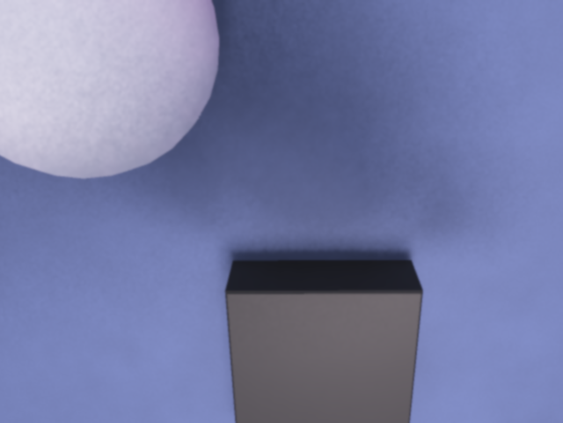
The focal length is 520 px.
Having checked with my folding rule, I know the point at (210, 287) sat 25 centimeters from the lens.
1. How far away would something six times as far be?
150 centimeters
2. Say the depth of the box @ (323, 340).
22.6 centimeters
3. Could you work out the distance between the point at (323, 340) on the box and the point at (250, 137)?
9.3 centimeters
